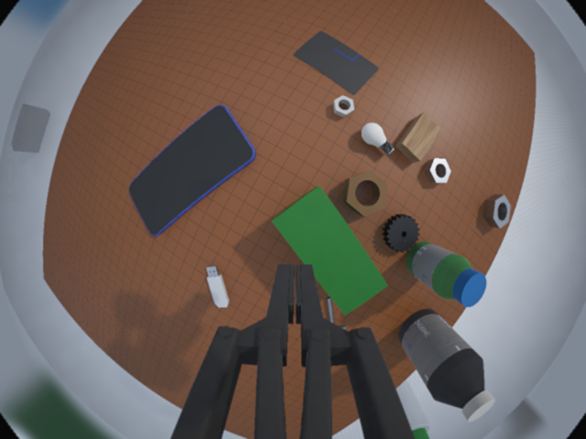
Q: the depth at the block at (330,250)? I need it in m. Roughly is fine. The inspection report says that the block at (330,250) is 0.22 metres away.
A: 0.22 metres
